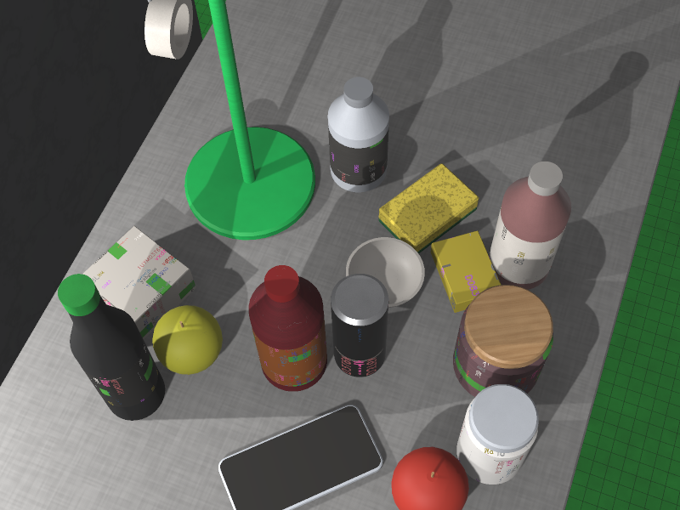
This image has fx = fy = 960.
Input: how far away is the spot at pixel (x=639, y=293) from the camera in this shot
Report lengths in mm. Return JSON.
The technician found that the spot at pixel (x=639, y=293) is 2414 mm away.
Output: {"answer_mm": 2414}
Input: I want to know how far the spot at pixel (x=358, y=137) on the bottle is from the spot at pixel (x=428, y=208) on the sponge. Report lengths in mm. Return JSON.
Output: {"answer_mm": 159}
